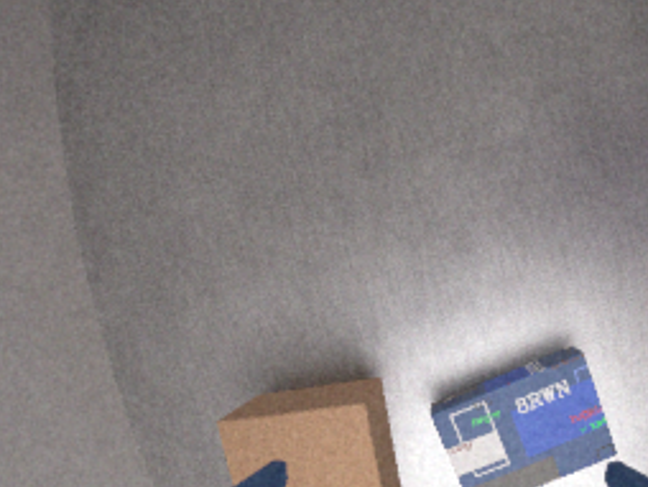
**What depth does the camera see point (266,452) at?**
24 cm

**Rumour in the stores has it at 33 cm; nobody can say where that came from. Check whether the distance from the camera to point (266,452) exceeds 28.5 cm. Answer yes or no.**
No

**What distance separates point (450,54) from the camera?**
29.3 cm

